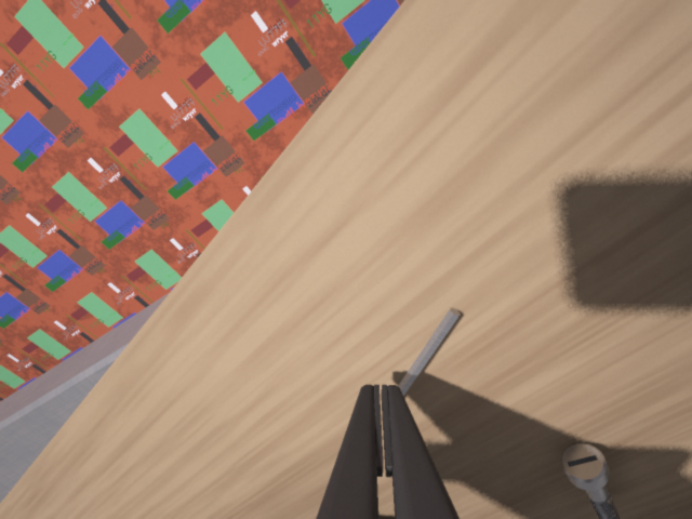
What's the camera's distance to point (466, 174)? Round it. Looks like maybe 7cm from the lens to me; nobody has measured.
It's 10cm away.
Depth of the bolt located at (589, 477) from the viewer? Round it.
Estimated at 15cm.
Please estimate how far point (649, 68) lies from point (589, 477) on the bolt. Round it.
It's about 14cm.
